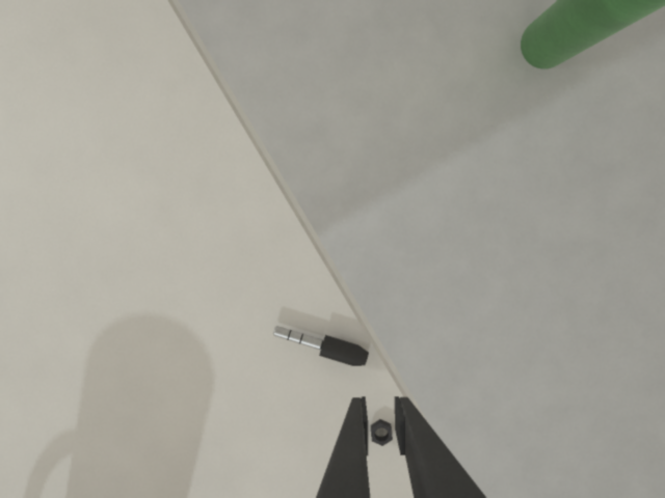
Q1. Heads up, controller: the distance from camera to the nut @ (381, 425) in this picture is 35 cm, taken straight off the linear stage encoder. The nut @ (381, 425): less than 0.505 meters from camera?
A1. Yes

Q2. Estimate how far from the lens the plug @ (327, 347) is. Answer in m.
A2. About 0.339 meters

